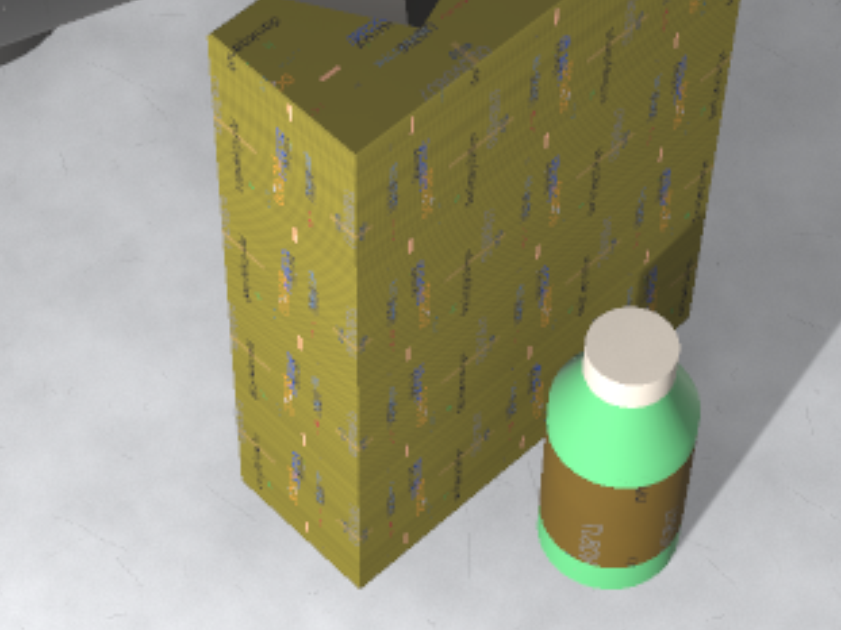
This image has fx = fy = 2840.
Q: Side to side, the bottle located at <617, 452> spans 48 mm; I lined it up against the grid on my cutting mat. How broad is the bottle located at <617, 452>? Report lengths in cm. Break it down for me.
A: True size: about 4.8 cm (your figure)
So the width is 4.8 cm.
